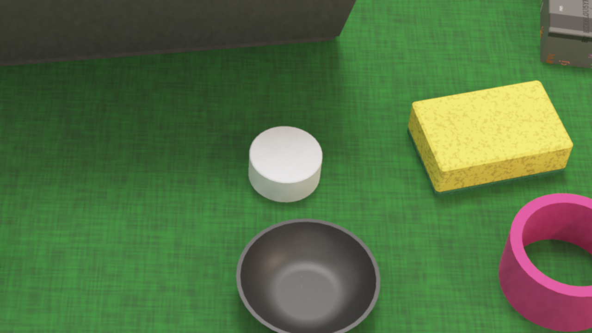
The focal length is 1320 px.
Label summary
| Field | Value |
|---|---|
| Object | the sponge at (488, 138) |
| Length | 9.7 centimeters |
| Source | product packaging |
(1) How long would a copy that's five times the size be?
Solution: 48.5 centimeters
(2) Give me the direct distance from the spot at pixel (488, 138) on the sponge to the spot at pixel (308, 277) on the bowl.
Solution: 15.2 centimeters
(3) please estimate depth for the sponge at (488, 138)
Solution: 85.1 centimeters
